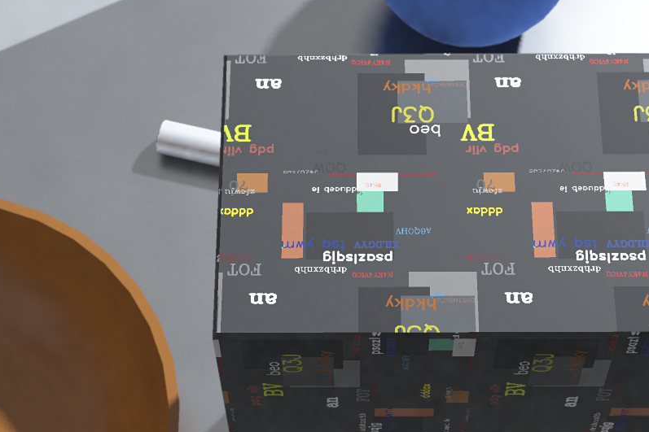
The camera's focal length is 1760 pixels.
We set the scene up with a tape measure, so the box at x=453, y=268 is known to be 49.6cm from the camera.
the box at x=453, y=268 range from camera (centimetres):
49.6
